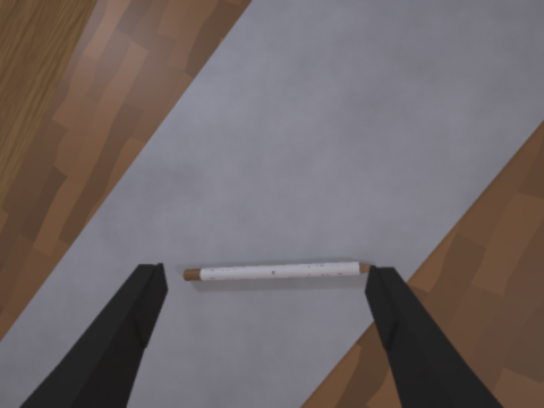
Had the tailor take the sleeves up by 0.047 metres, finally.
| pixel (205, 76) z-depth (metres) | 0.267 |
